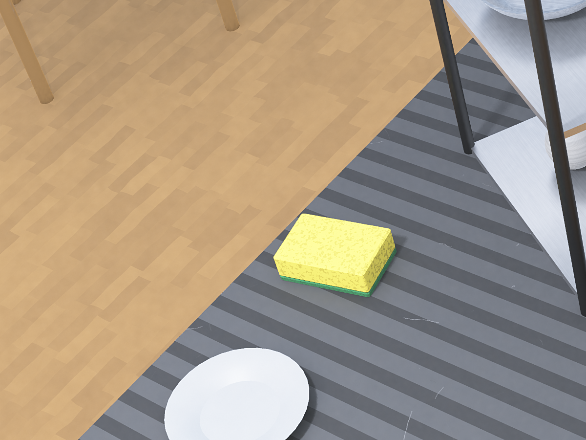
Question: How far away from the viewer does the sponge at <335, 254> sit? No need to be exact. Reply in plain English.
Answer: Around 1.6 m.

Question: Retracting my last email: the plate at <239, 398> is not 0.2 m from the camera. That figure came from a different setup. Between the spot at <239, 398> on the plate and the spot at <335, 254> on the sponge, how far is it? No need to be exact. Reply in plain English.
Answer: Just about 0.2 m.

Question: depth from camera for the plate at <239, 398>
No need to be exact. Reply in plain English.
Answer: Roughly 1.6 m from the viewpoint.

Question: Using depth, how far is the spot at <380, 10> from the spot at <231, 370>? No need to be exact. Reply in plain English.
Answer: Somewhere around 1.6 m.

